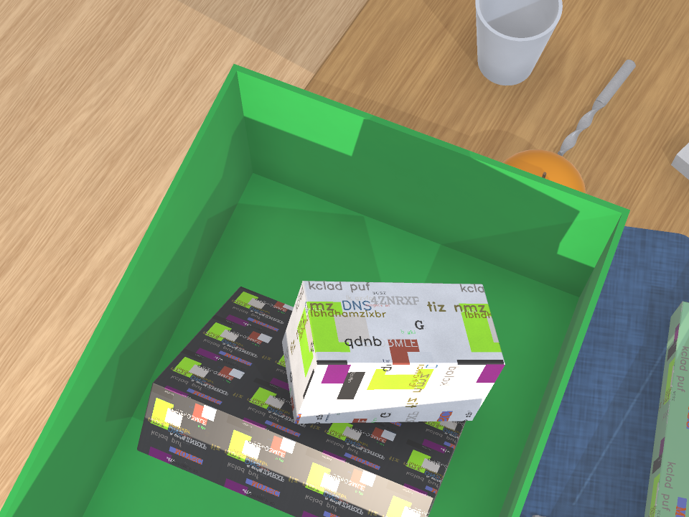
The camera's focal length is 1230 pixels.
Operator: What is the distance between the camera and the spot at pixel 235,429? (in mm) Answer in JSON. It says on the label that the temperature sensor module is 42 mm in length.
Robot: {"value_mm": 811}
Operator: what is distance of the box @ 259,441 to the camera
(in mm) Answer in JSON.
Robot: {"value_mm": 809}
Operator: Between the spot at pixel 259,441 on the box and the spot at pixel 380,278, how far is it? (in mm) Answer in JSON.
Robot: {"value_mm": 238}
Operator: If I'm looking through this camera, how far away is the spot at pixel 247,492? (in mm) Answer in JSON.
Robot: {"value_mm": 828}
